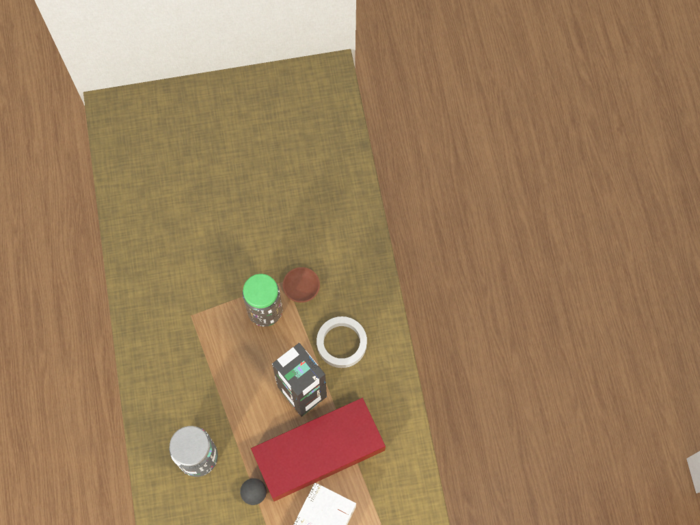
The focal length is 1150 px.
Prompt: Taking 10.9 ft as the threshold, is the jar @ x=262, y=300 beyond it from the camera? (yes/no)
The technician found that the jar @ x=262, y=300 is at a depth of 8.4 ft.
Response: no

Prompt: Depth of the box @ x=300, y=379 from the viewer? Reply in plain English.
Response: That's 8 ft.

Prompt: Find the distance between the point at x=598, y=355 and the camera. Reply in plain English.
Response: The camera is 12.3 ft from the point at x=598, y=355.

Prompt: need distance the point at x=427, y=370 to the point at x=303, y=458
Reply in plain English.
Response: I get 4 ft.

